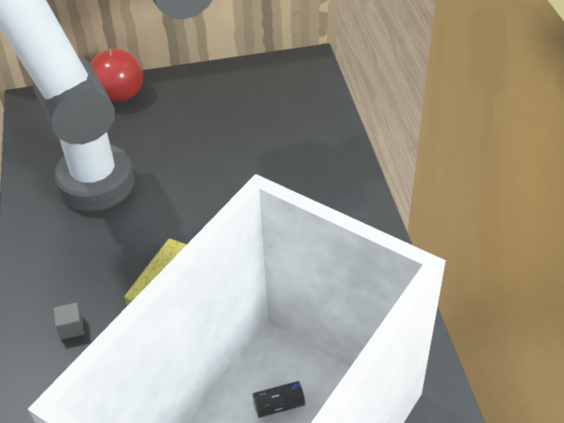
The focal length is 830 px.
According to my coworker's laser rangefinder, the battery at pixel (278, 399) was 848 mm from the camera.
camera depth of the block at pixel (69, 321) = 923 mm
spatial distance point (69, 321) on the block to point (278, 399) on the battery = 254 mm
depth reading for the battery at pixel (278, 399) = 848 mm
